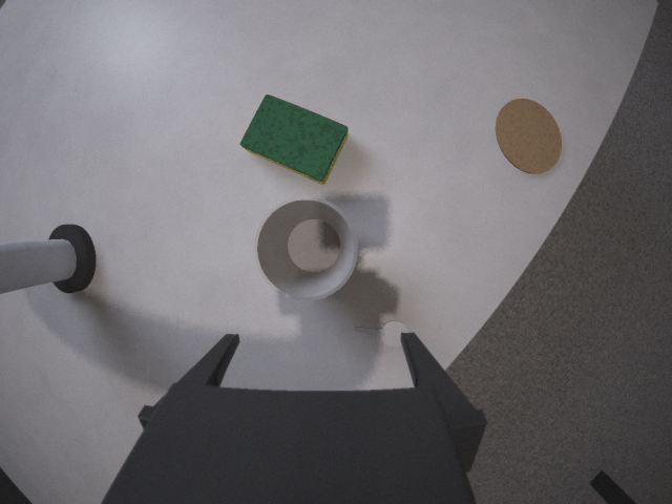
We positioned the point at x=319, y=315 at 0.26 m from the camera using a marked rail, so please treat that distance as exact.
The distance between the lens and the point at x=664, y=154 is 0.769 m.
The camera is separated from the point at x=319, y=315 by 0.26 m.
